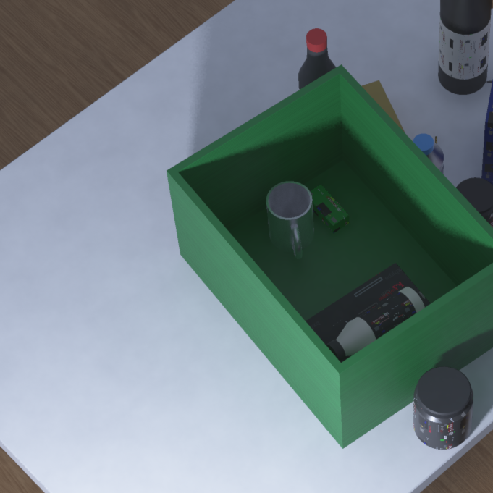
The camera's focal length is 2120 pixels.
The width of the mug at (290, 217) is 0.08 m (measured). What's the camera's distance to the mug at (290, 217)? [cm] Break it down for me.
Real span = 8.0 cm (from the question)
Endpoints: (268, 221), (313, 218)
Span in the image = sqrt((313 - 268)^2 + (221 - 218)^2) = 45 px
Depth = focal length * real span / span in the image = 2120 * 8.0 / 45 = 376.9 cm
